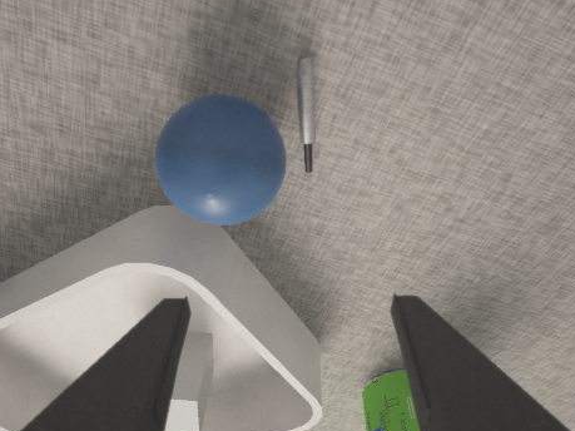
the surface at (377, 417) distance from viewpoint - 291 millimeters.
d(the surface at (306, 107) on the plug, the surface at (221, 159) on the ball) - 55 millimeters.
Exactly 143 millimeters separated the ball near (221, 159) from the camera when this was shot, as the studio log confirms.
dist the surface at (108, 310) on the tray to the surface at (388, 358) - 213 millimeters.
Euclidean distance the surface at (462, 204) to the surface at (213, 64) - 151 millimeters.
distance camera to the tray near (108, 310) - 276 millimeters.
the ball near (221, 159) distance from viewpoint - 143 millimeters.
